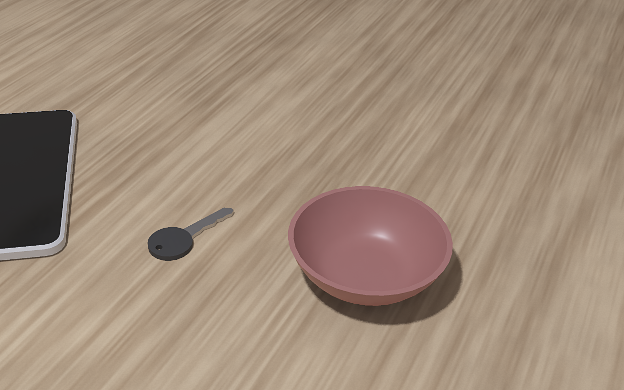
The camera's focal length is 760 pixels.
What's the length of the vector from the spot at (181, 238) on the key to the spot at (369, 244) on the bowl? 0.108 m.
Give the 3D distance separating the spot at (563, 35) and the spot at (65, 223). 0.455 m.
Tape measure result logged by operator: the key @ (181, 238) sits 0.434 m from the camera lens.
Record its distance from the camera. 0.434 m.
